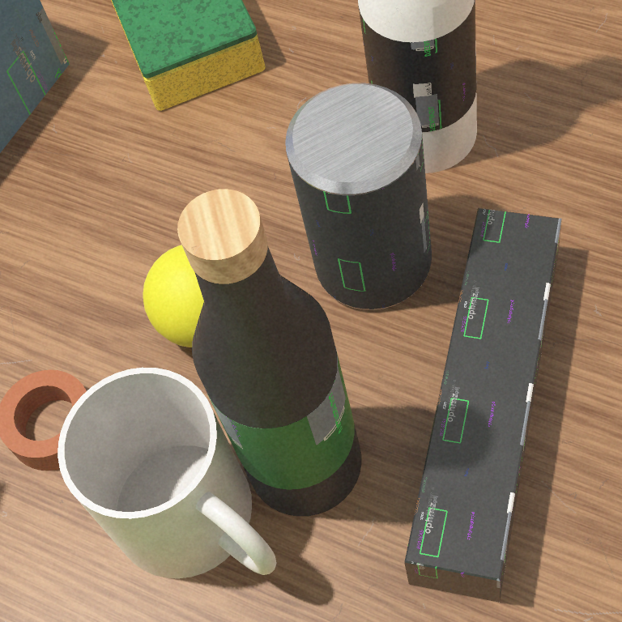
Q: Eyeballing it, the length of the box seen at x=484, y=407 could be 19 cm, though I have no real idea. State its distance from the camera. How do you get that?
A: Real size ≈ 20.2 cm
Edge pixels: (450, 592), (514, 212)
Size in the image = √((514 − 450)² + (592 − 212)²) = 385 px
Focal length ≈ 1210 px
Distance from the camera = focal length × real size / size in the image = 1210 × 20.2 / 385 = 63.5 cm
